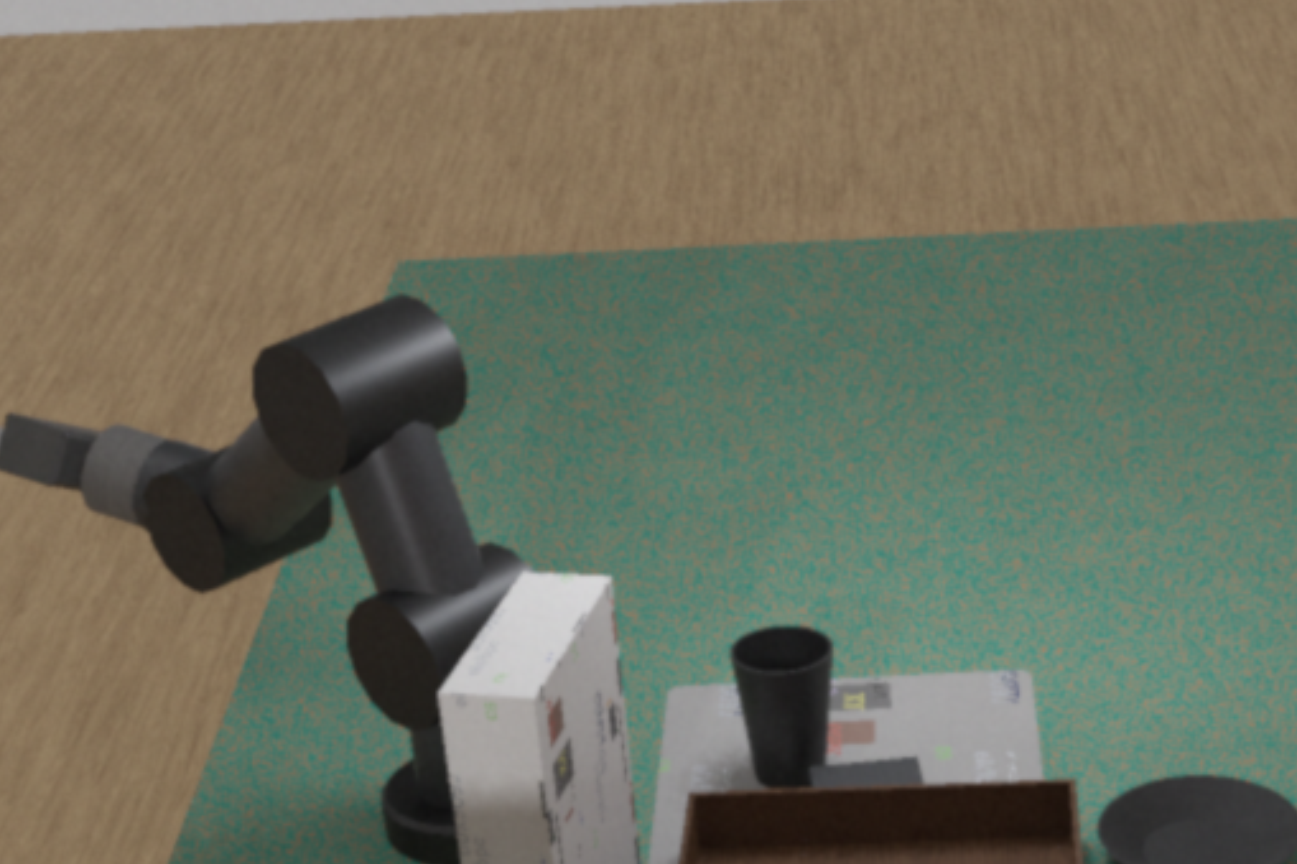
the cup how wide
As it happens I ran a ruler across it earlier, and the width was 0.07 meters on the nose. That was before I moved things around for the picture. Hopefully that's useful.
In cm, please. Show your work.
True size = 7.0 cm, as given
Answer: 7.0 cm
